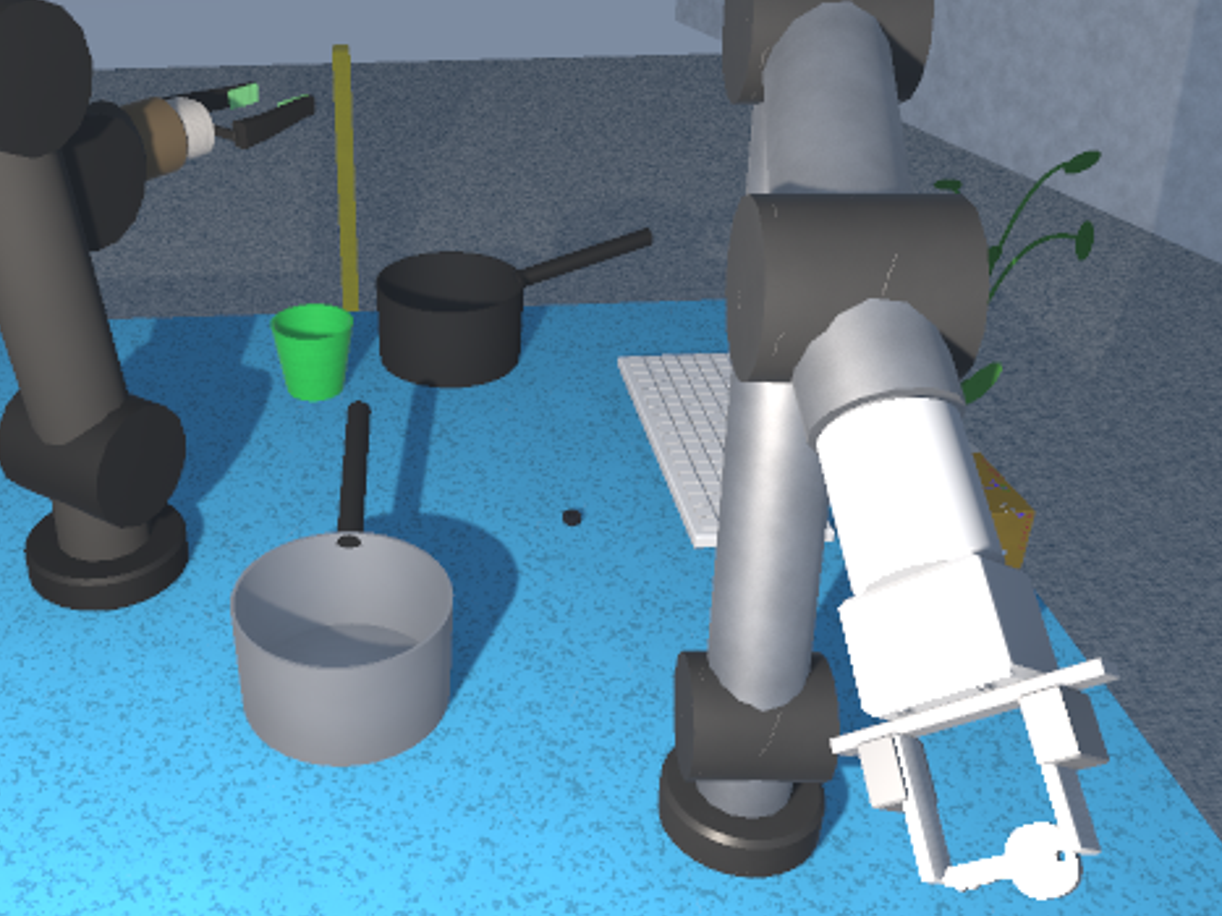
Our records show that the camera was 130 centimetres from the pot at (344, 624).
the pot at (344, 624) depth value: 130 centimetres
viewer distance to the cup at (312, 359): 166 centimetres
